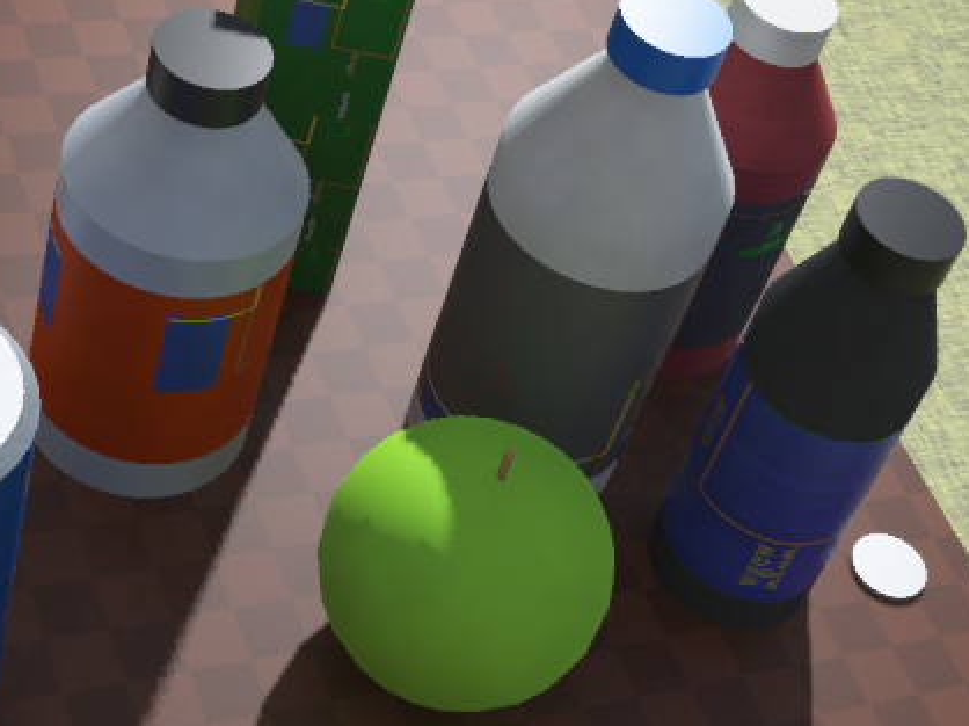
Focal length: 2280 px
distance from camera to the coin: 697 mm
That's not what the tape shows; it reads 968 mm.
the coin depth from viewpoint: 968 mm
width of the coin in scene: 32 mm
